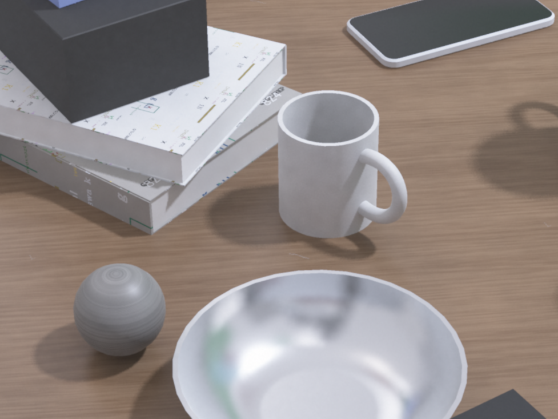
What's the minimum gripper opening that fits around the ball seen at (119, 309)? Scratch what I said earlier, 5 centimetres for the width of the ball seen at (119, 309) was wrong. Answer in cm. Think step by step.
Distance ≈ 93.4 cm
Opposite edges: (87, 342), (152, 277)
Size in the image = √((152 - 87)² + (342 - 277)²) = 92 px
Focal length ≈ 1550 px
Actual size = distance × size in the image / focal length = 93.4 × 92 / 1550 = 5.5 cm
